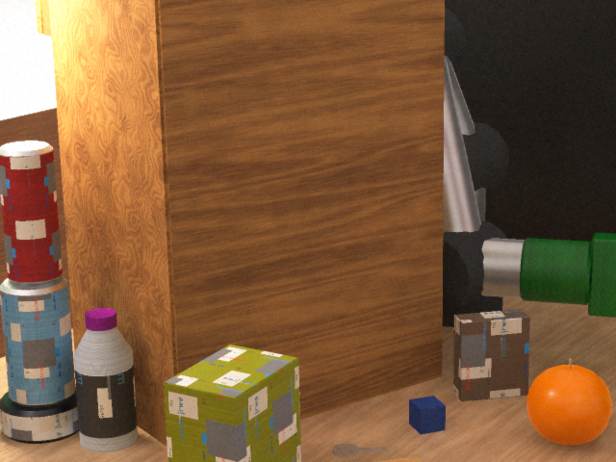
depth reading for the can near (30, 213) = 1.28m.
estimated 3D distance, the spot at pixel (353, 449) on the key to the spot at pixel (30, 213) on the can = 0.38m.
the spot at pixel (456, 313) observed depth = 1.62m.
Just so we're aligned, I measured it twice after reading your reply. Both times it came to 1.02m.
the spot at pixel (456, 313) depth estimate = 1.02m.
